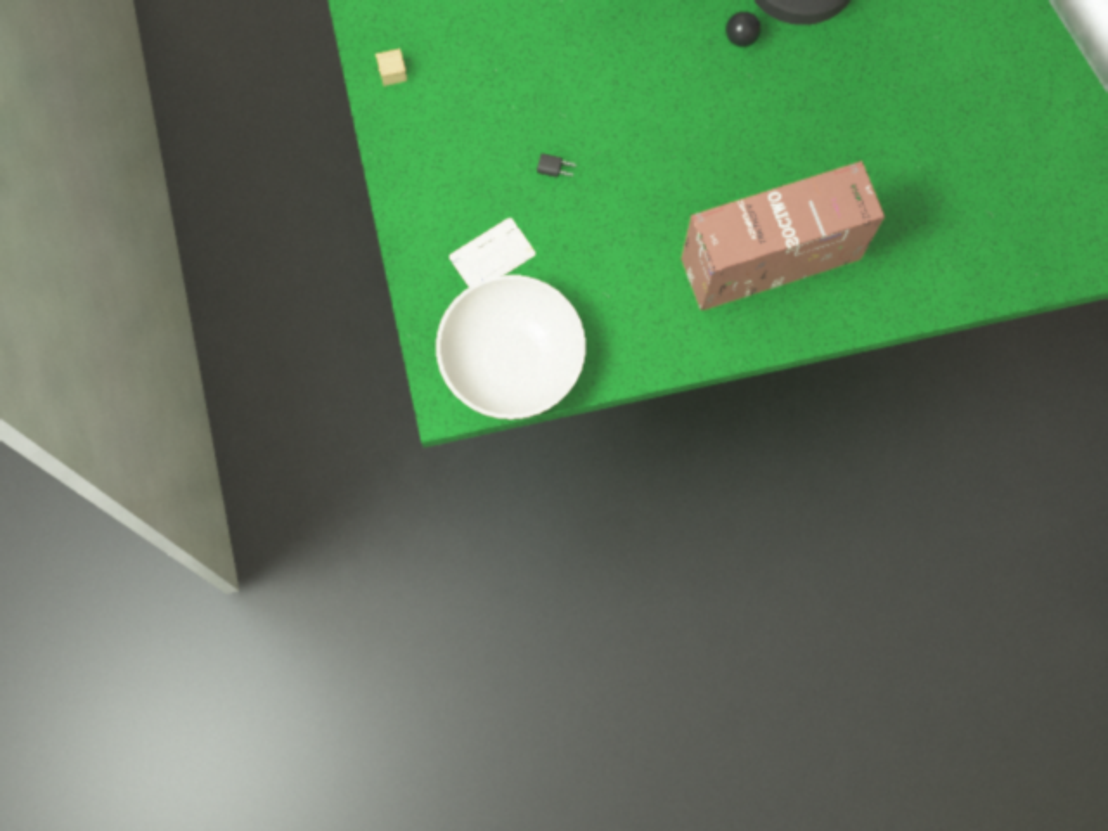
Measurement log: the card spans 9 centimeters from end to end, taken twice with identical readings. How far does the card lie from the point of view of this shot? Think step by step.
True size = 9.0 cm (your figure)
Edges: (461, 274), (522, 236)
Apparent size = sqrt((522 - 461)**2 + (274 - 236)**2) = 72 px
Focal length ~ 1620 px
Distance from the camera = focal length * true size / apparent size = 1620 * 9.0 / 72 = 202.5 cm
